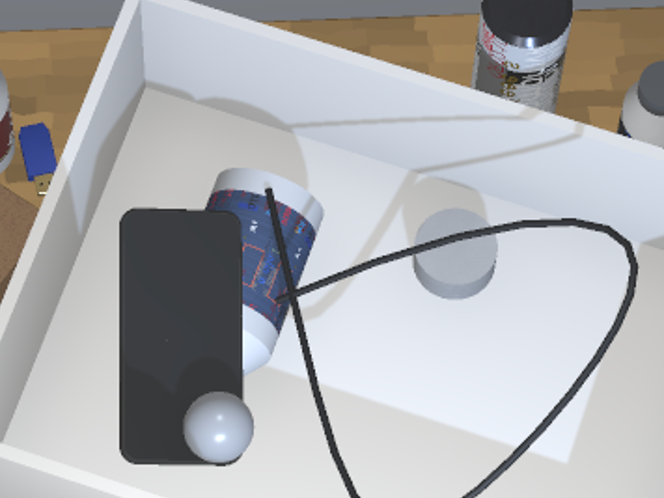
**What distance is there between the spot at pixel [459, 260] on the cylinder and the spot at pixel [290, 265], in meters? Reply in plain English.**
About 0.11 m.

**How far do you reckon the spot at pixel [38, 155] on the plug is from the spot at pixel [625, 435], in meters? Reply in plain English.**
About 0.39 m, straight-line.

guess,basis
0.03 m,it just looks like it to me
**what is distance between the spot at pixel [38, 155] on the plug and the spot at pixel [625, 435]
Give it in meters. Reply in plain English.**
Somewhere around 0.39 m.

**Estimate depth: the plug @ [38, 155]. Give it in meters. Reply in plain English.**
2.14 m, roughly.

